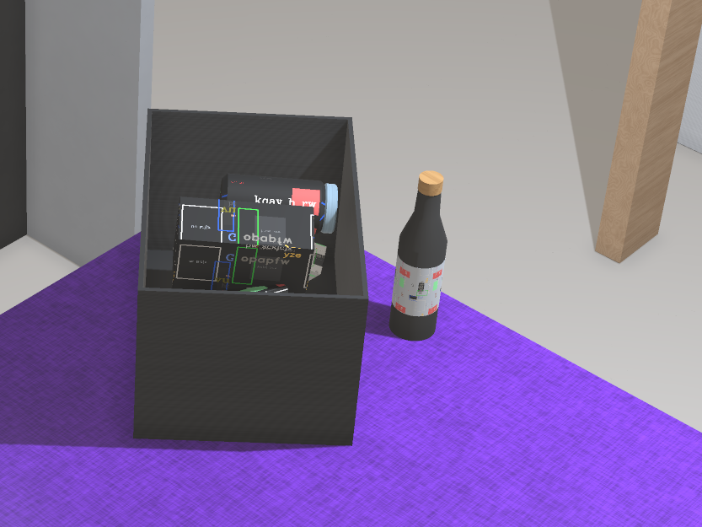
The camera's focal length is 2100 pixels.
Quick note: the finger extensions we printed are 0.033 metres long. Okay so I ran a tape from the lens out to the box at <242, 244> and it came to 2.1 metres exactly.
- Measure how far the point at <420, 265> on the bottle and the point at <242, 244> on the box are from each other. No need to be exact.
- ~0.2 metres
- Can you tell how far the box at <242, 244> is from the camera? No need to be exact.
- 2.1 metres
